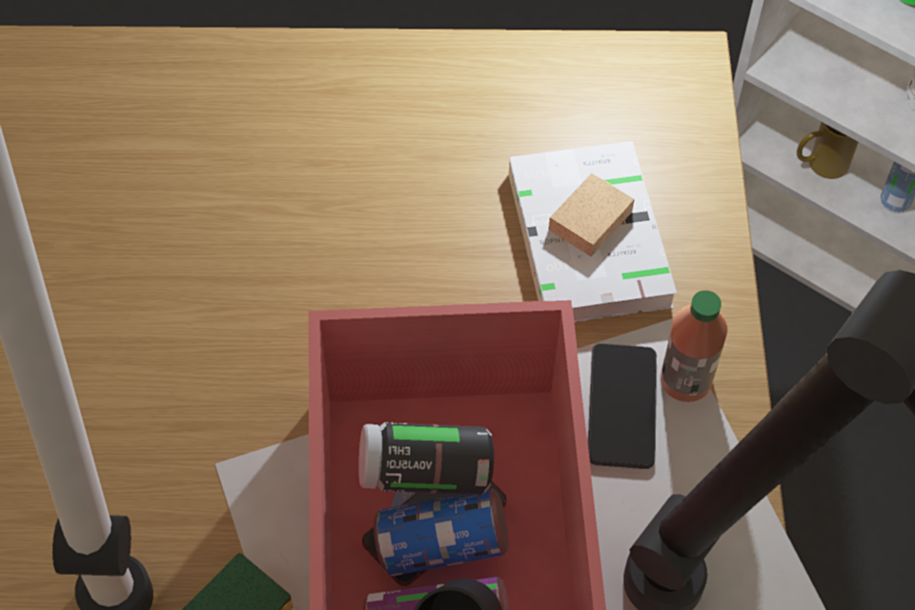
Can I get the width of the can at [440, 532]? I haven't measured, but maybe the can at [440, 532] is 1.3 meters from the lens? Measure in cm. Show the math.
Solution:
Depth ~ 151.6 cm
Opposite edges: (434, 499), (446, 565)
Apparent span = sqrt((446 - 434)**2 + (565 - 499)**2) = 67 px
Focal length ~ 1560 px
True span = depth * apparent span / focal length = 151.6 * 67 / 1560 = 6.5 cm
